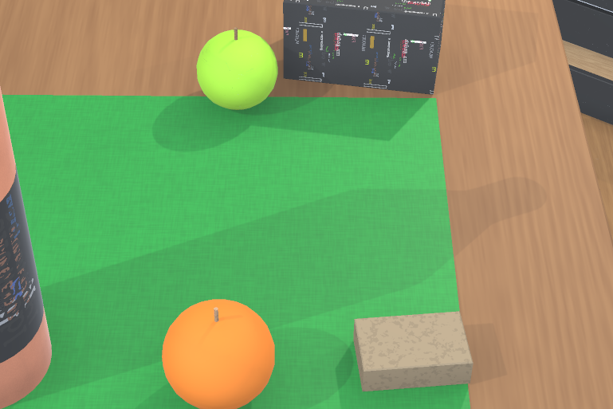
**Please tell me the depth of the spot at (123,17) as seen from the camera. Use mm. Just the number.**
1090

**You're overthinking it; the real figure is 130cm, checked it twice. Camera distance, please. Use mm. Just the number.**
1300

